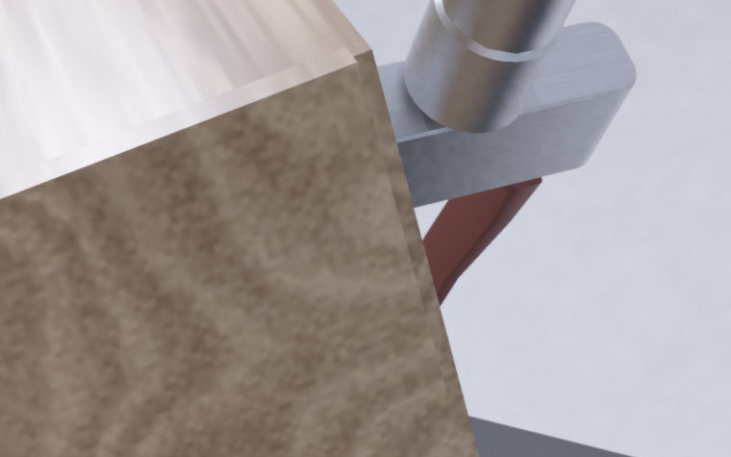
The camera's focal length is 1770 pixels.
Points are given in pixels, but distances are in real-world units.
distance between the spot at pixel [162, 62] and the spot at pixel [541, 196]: 203 centimeters
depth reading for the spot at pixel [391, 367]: 31 centimeters
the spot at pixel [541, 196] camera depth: 231 centimeters
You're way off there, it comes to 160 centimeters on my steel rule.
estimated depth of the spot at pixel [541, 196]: 160 centimeters
